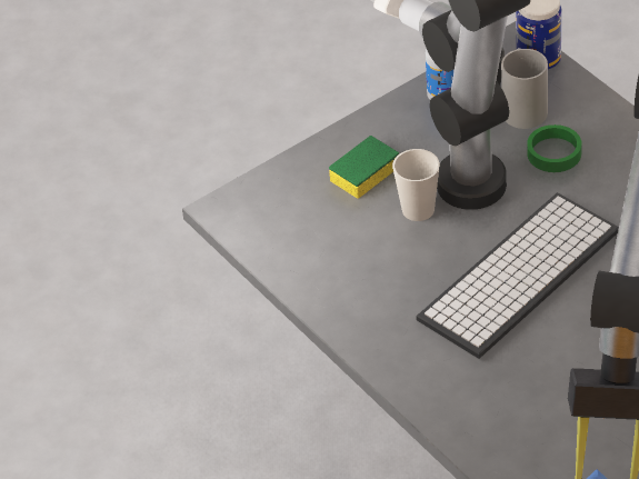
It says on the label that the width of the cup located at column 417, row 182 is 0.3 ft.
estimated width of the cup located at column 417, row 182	0.3 ft
